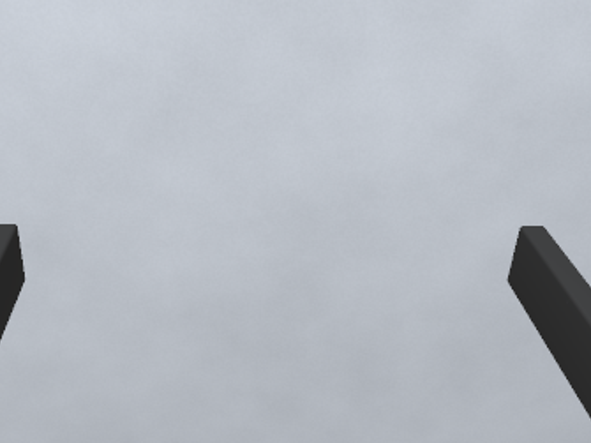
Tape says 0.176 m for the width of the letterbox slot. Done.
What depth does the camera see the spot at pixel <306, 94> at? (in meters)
0.176 m.

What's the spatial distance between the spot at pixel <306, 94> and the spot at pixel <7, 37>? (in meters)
0.077 m.

